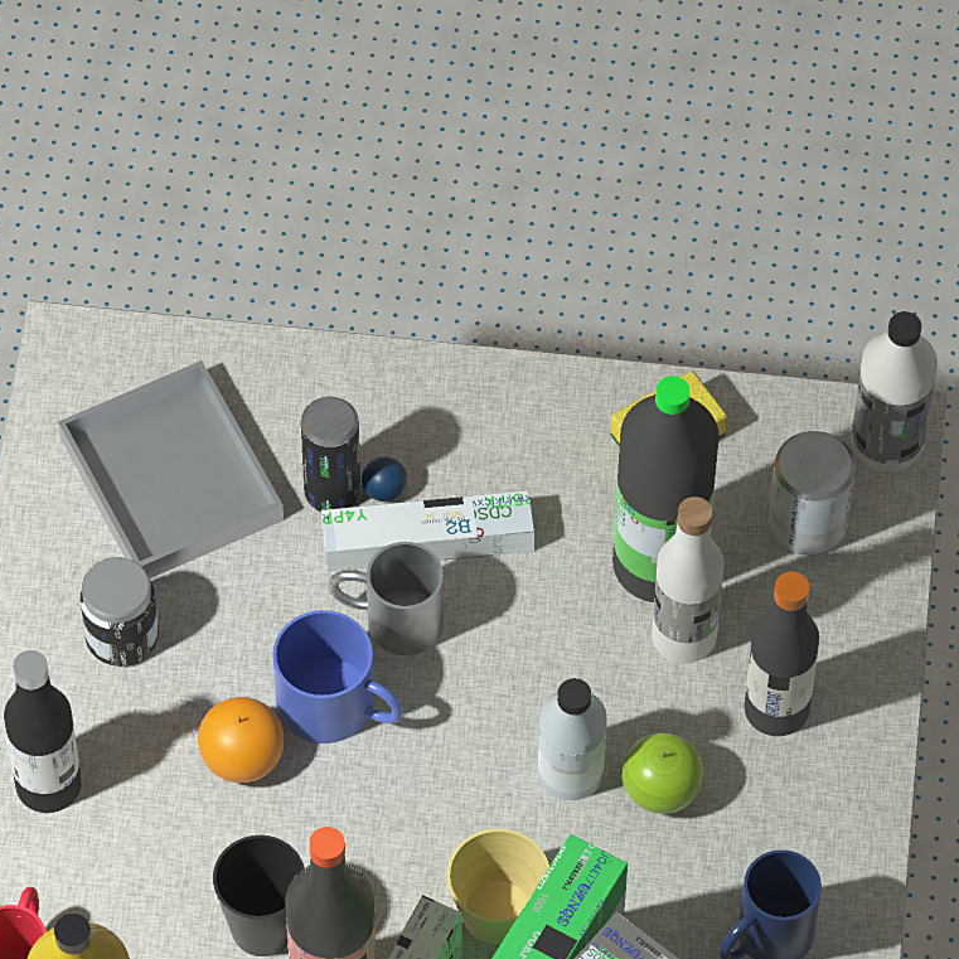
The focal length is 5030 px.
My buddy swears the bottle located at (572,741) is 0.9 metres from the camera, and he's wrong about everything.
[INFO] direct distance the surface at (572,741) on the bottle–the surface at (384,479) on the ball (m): 0.4
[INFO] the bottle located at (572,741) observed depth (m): 4.5
